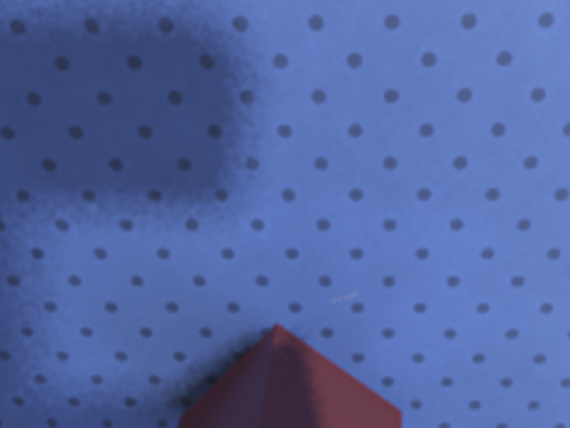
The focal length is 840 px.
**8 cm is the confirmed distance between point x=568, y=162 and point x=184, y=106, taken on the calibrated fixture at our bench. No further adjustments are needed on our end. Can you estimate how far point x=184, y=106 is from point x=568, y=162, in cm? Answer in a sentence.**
The answer is 8 centimetres.

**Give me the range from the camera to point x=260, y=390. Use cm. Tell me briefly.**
17.9 centimetres.

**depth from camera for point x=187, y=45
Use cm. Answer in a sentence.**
The depth is 17.1 centimetres.

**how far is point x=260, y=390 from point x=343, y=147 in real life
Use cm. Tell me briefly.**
5.4 centimetres

